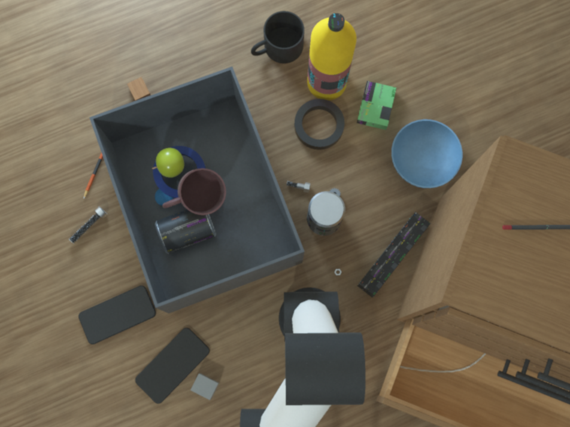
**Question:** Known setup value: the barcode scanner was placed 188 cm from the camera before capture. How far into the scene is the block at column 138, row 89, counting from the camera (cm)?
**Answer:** 168.5

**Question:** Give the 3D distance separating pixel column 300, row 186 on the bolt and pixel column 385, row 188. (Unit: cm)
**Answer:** 18.5

